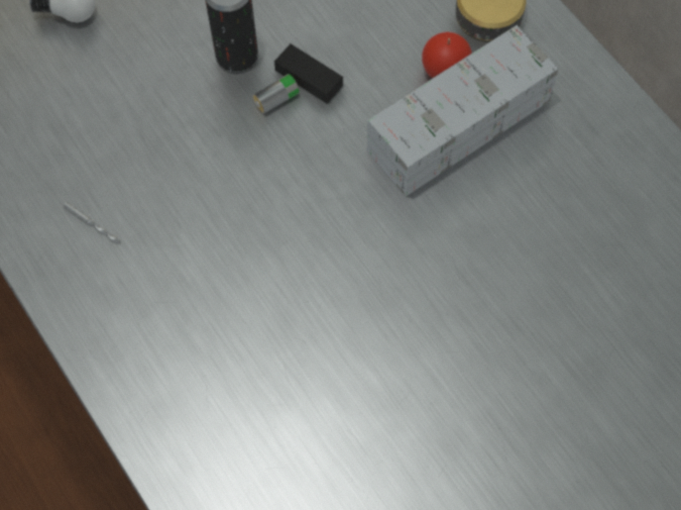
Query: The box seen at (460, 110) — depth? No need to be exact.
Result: 1.4m.
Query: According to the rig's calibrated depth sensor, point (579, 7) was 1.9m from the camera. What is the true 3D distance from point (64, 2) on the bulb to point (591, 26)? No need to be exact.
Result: 0.8m.
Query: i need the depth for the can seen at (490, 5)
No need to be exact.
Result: 1.5m.
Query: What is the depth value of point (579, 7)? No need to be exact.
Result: 1.9m.
